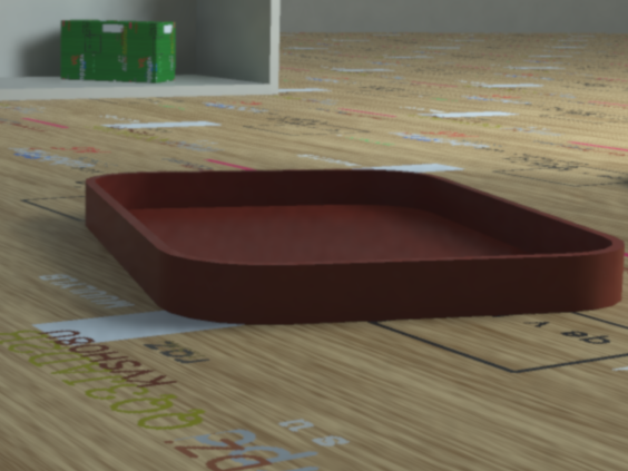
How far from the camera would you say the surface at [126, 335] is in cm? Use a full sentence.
The distance from the camera to the surface at [126, 335] is 56.9 centimetres.

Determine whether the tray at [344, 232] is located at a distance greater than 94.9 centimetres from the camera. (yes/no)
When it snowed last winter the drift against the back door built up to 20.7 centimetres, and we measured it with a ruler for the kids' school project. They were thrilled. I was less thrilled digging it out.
No

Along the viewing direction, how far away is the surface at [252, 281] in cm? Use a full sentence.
The camera sees the surface at [252, 281] at a depth of 58.8 centimetres.

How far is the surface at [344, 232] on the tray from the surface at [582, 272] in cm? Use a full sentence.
As the crow flies, the surface at [344, 232] on the tray to the surface at [582, 272] is 20.1 centimetres.

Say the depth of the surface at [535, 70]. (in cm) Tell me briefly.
The surface at [535, 70] is at a depth of 255.5 centimetres.

